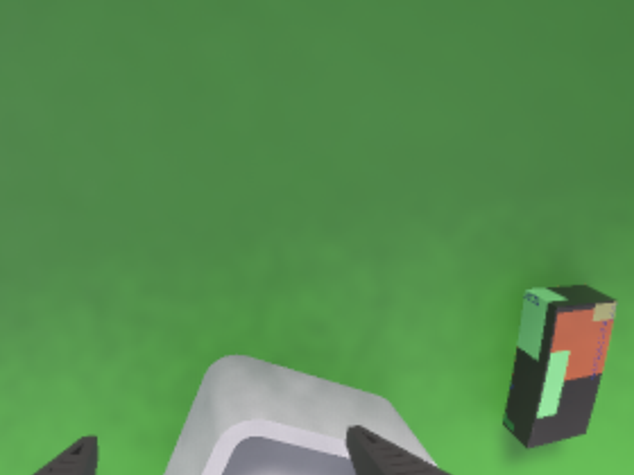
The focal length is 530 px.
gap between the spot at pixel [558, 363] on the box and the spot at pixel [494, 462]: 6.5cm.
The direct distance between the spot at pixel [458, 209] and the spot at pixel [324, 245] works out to 5.3cm.
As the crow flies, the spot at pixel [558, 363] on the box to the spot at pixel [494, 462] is 6.5cm.
